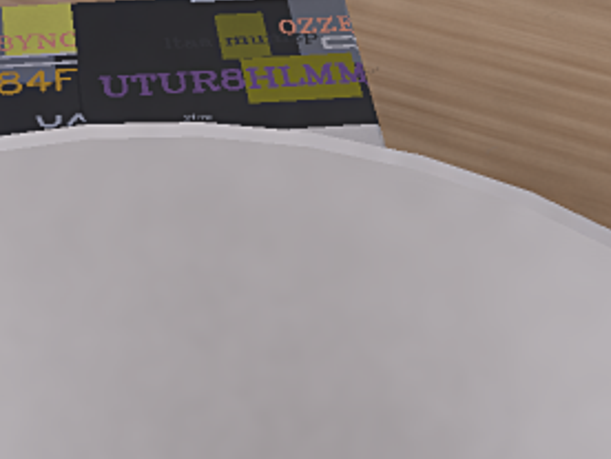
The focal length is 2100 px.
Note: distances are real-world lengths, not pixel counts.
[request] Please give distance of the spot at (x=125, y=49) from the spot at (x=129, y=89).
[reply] 0.4 inches.
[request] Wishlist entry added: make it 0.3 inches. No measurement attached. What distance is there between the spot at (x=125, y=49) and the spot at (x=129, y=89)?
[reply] 0.4 inches.
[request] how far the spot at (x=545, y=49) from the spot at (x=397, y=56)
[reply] 1.1 inches.
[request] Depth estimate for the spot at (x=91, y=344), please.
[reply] 11.6 inches.
